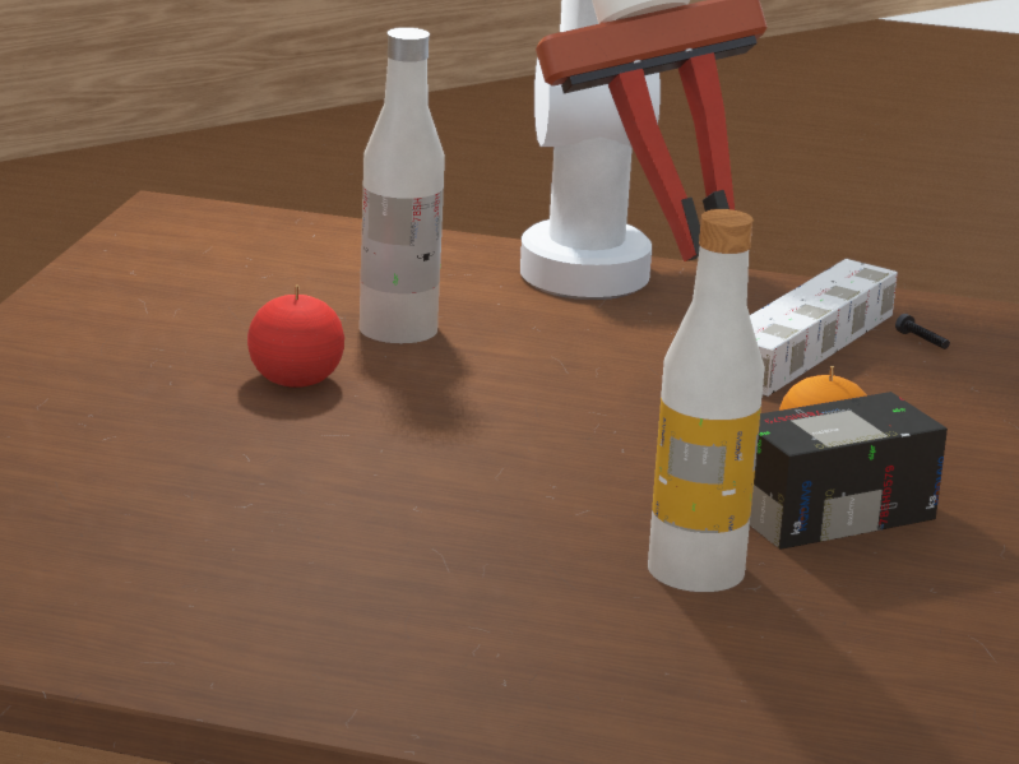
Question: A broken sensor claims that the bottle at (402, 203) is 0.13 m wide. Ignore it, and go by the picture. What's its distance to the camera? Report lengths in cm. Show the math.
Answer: Real size ≈ 5.8 cm
Edge pixels: (364, 184), (443, 187)
Apparent size = √((443 − 364)² + (187 − 184)²) = 79 px
Focal length ≈ 2470 px
Depth = focal length × real size ÷ apparent size = 2470 × 5.8 ÷ 79 = 181.3 cm
